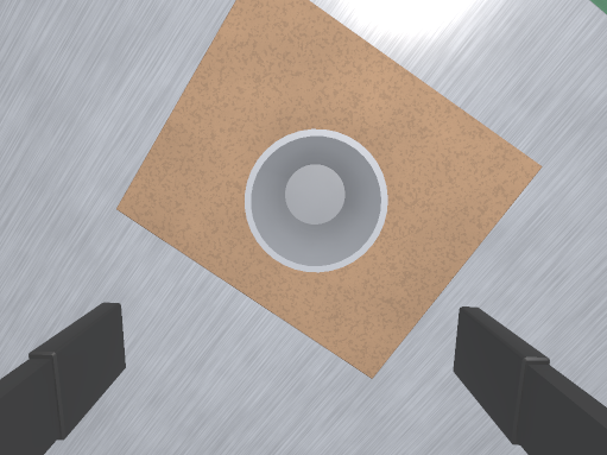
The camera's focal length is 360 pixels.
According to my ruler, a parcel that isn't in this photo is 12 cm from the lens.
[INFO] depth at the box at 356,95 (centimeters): 23.3
